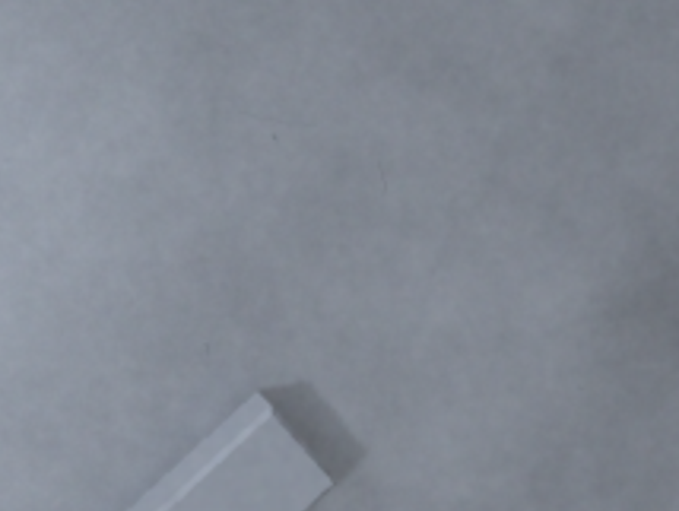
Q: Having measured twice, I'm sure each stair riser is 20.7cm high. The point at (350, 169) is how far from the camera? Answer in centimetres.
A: Roughly 26.7cm.
